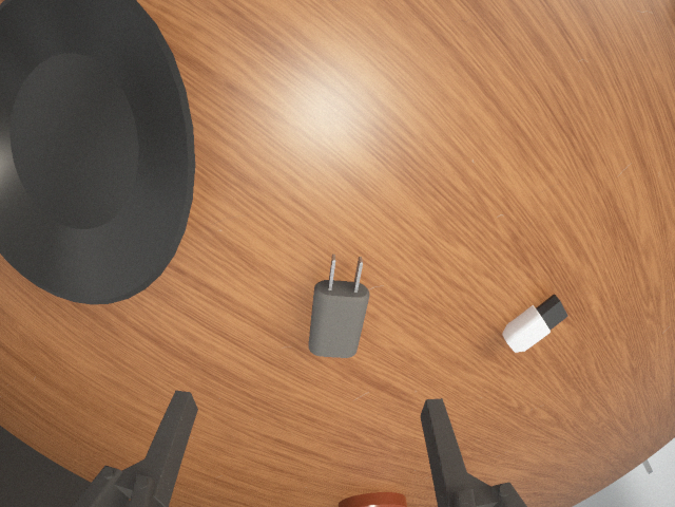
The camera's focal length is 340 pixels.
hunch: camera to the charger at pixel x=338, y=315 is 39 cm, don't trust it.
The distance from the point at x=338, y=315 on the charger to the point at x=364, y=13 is 13.8 cm.
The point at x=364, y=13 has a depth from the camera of 11.1 cm.
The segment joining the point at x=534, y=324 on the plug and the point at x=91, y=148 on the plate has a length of 26.3 cm.
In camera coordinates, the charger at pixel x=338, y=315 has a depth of 16.6 cm.
